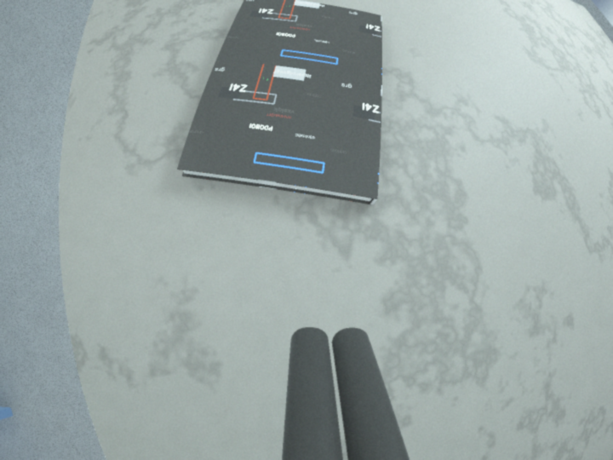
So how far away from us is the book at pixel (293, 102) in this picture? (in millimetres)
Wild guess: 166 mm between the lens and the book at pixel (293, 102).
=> 201 mm
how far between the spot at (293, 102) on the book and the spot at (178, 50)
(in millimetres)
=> 122 mm
